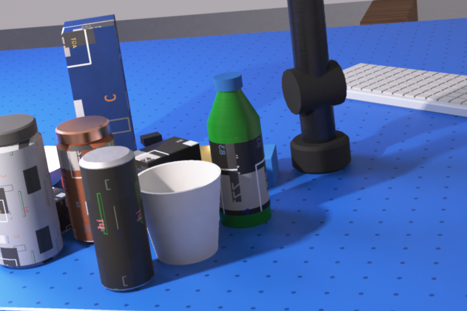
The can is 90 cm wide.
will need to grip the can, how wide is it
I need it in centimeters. About 5.2 cm, going by the photo. Is 90 cm a typo?
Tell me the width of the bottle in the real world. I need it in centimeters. 5.6 cm
